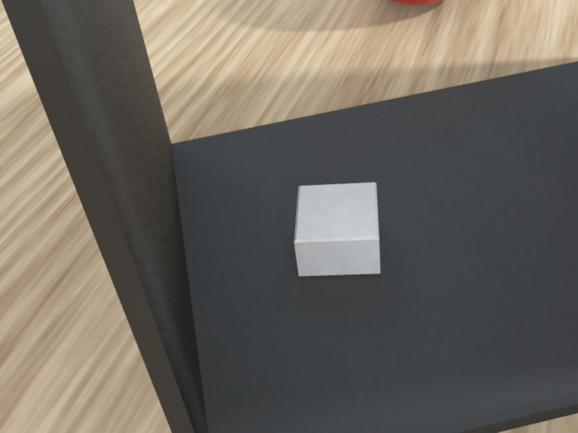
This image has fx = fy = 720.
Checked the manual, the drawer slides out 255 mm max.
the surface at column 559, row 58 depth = 350 mm
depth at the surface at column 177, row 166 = 309 mm
